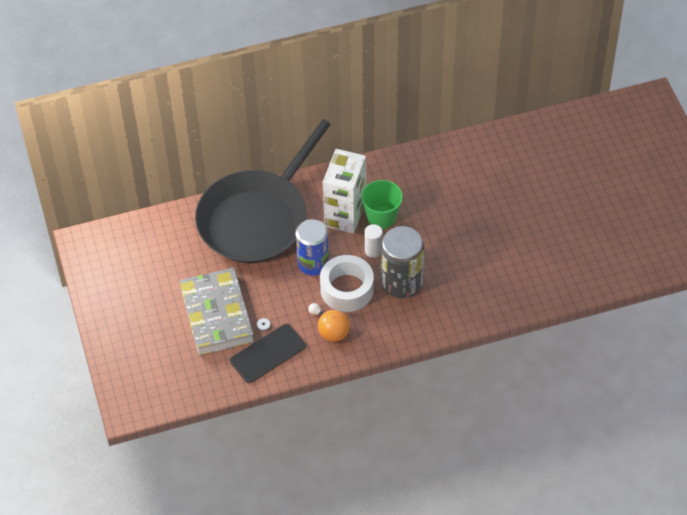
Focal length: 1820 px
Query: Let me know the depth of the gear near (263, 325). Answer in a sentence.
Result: The gear near (263, 325) sits about 3.77m away.
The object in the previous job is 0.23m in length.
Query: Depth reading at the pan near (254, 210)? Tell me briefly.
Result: 3.94m from the camera.
